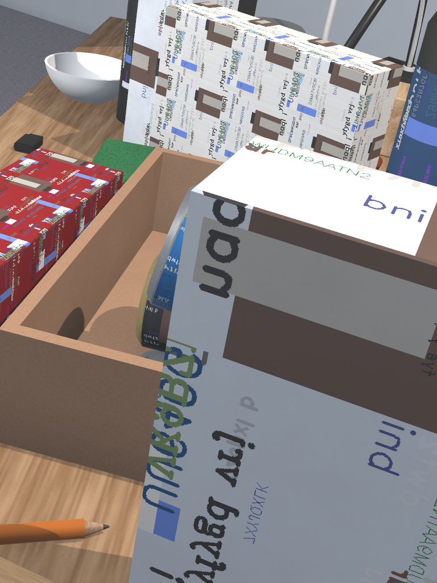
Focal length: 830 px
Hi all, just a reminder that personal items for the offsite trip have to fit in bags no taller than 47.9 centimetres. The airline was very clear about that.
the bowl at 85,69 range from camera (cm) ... 102.3
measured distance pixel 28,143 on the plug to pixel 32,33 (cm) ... 407.5
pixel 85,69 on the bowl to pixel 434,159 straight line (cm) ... 46.8
